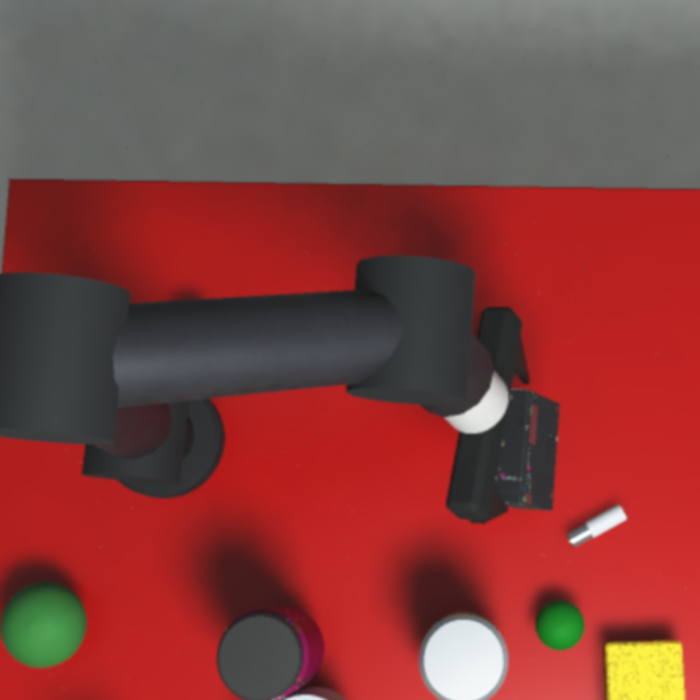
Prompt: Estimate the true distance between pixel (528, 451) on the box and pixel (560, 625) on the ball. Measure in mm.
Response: 193

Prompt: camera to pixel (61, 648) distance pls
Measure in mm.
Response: 1185

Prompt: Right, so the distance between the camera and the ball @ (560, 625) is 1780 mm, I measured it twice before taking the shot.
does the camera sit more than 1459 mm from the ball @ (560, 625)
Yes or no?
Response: Yes

